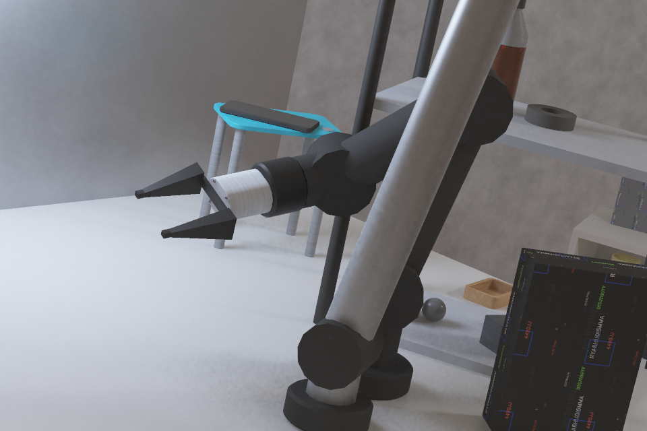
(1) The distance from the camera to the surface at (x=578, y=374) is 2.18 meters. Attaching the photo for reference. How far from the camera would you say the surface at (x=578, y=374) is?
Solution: According to the information above, 2.18 meters.
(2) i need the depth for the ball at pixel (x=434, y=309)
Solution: The camera is 2.5 meters from the ball at pixel (x=434, y=309).
